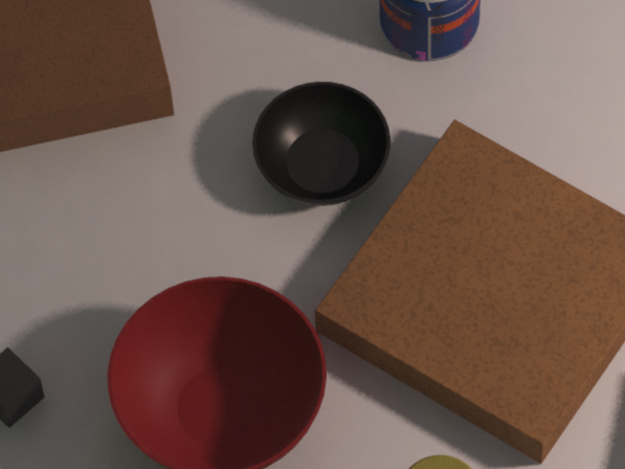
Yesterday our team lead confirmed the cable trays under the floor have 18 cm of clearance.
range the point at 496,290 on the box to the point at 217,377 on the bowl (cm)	23
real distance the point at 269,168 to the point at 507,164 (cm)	19
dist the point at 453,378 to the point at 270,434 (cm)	15
